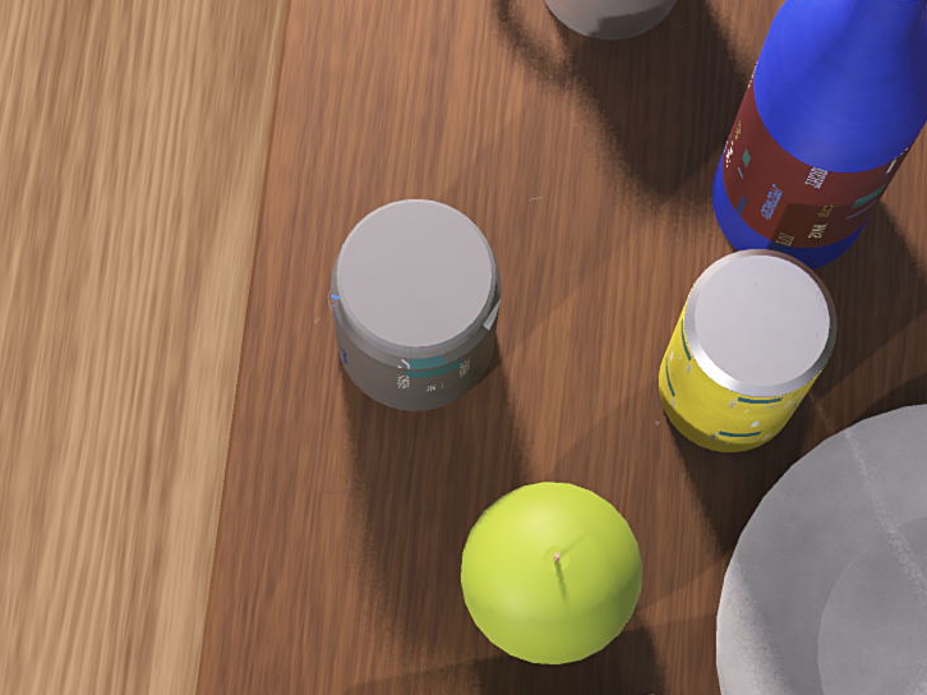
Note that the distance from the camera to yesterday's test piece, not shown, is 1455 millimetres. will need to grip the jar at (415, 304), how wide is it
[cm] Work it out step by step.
Depth ≈ 107.8 cm
Edges: (332, 305), (498, 305)
Size in pixels = 498 - 332 = 166 px
Focal length ≈ 2480 px
True size = depth × size in pixels / focal length = 107.8 × 166 / 2480 = 7.2 cm
